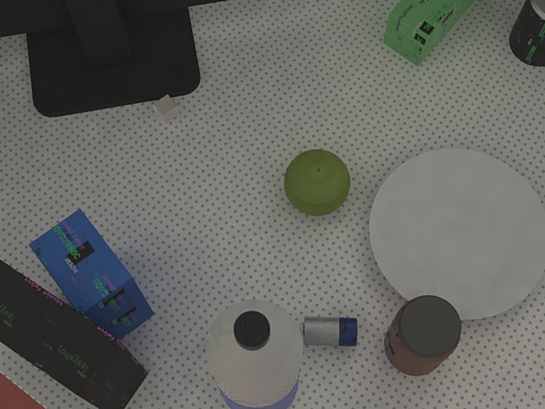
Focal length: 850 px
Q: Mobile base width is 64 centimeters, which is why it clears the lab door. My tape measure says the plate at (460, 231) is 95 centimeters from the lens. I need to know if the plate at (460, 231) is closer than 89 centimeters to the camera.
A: no
